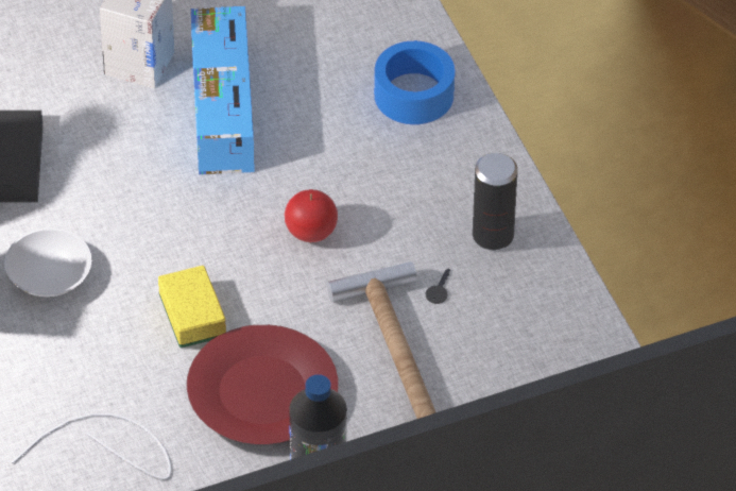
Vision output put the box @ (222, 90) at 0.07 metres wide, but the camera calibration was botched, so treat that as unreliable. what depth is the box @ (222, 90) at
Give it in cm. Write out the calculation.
Actual span ≈ 7.2 cm
Opposite edges: (194, 91), (250, 88)
Span in the image = √((250 - 194)² + (91 - 88)²) = 56 px
Focal length ≈ 3860 px
Depth = focal length · actual span / span in the image = 3860 · 7.2 / 56 = 496.3 cm
